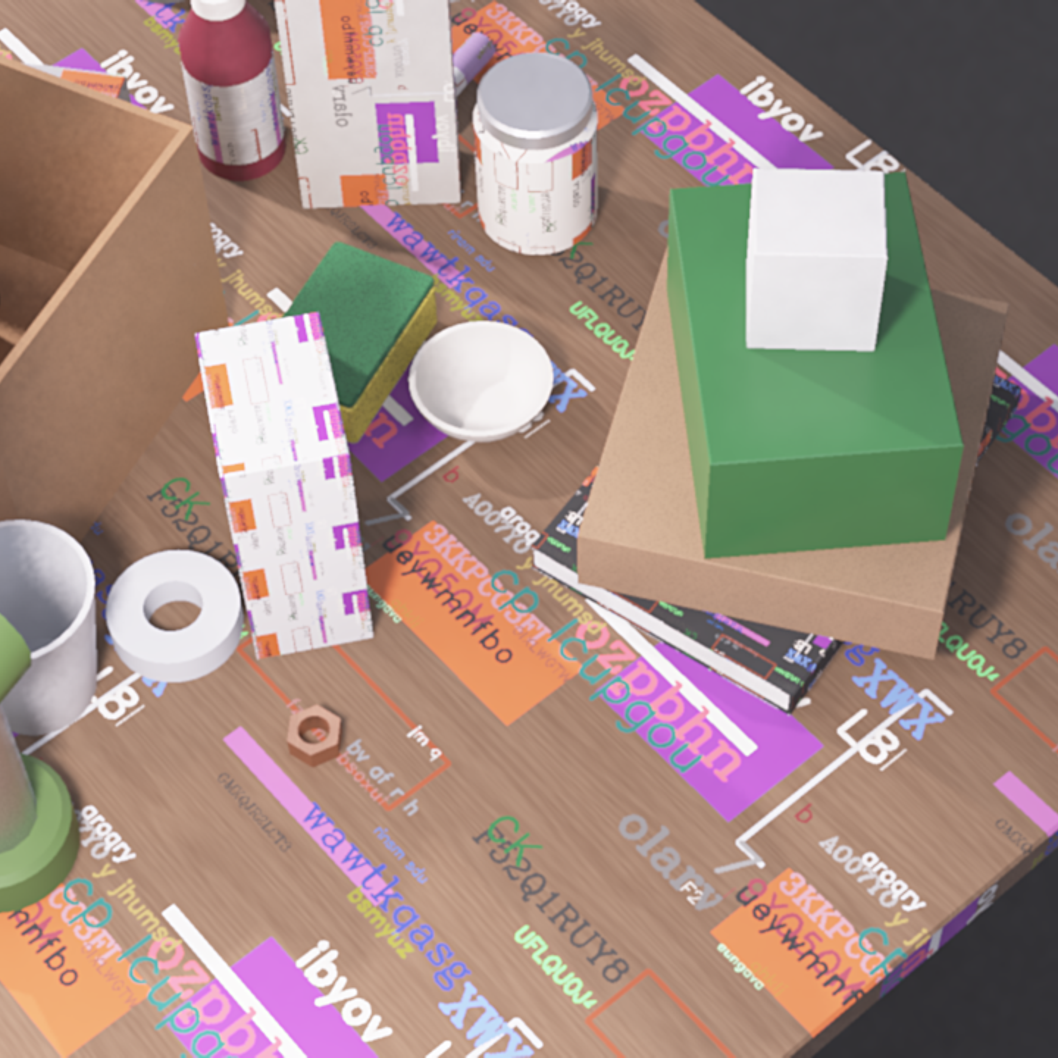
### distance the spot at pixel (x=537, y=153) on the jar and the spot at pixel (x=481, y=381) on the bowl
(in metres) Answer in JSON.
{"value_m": 0.13}

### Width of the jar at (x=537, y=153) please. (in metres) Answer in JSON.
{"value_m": 0.07}

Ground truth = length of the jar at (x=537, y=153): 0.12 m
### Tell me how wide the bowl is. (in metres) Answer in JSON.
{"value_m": 0.08}

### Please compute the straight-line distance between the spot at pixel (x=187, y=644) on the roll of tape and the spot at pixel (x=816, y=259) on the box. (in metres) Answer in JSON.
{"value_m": 0.4}

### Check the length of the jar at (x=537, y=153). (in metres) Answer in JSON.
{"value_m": 0.12}

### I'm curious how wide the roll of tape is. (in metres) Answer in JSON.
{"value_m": 0.07}

